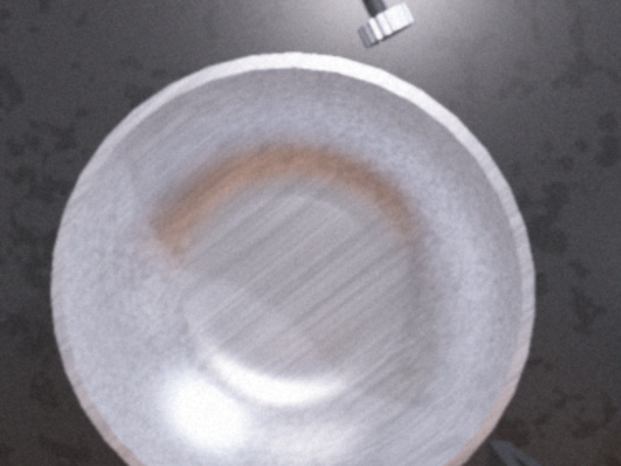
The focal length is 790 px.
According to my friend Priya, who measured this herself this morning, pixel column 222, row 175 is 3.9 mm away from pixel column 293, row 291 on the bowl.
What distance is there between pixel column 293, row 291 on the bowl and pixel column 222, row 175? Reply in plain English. It looks closer to 3.9 centimeters, so I'd double-check that 3.9 mm.
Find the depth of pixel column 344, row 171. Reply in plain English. It's about 22.1 centimeters away.
